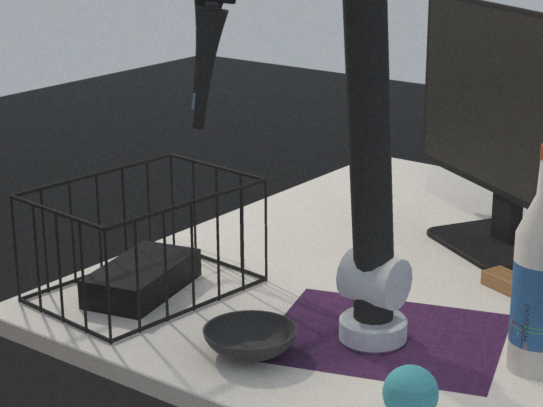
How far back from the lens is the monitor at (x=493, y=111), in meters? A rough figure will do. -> Roughly 1.8 m
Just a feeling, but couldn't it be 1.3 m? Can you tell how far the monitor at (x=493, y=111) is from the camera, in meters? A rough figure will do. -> Roughly 1.8 m
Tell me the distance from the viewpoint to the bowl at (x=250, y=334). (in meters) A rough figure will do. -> Roughly 1.5 m
